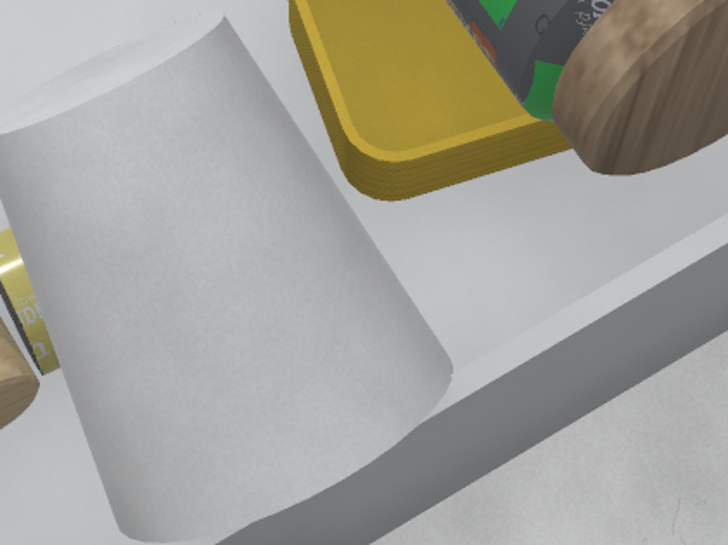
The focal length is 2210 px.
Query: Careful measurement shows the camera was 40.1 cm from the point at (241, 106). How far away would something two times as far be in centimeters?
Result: 80.2 cm
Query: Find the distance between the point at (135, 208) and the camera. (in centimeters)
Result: roughly 39.2 cm
